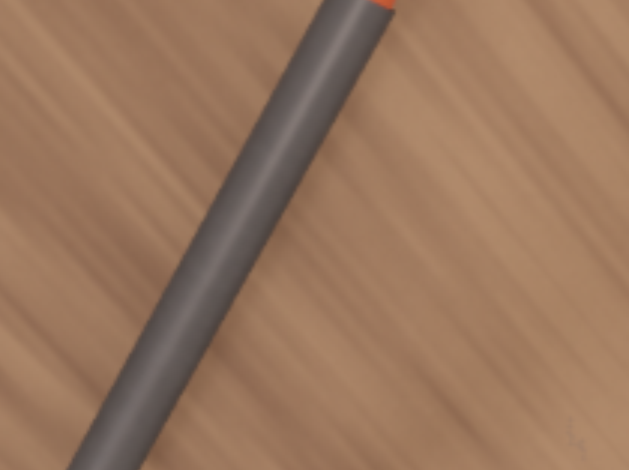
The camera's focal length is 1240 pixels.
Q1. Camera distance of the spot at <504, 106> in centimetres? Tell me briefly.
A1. Roughly 14.8 centimetres.

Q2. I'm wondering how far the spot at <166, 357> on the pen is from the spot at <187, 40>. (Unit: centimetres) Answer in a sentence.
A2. My estimate is 3.8 centimetres.

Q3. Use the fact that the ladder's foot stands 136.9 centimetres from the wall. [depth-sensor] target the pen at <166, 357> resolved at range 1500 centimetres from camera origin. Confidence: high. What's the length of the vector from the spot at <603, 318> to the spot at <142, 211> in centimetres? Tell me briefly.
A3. Approximately 5.9 centimetres.

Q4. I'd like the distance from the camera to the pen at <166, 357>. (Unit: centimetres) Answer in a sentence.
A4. Roughly 15.2 centimetres. The 1500 centimetres figure must have the wrong number or unit.

